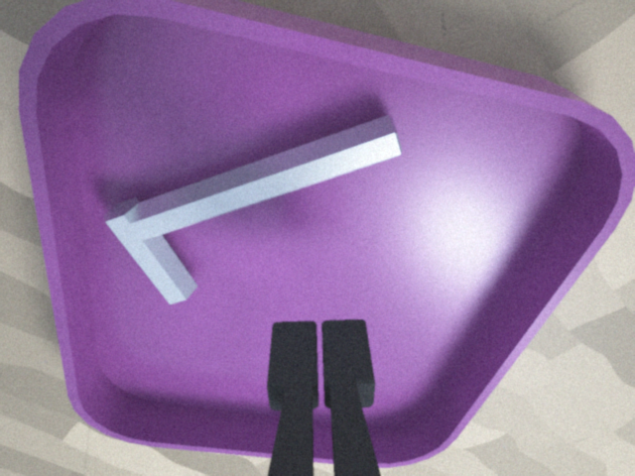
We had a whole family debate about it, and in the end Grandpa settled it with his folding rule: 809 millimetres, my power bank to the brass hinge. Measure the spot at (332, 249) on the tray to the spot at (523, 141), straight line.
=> About 49 millimetres
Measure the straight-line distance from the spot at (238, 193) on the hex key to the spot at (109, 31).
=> About 37 millimetres
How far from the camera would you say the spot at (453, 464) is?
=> About 176 millimetres
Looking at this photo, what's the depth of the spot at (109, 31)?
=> About 77 millimetres
